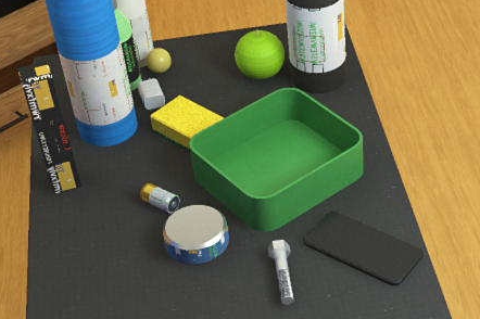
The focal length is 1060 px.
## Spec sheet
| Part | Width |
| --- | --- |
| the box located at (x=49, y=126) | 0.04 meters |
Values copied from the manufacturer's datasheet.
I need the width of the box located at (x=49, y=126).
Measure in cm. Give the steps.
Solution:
Actual span: about 4.0 cm (your figure)
Answer: 4.0 cm
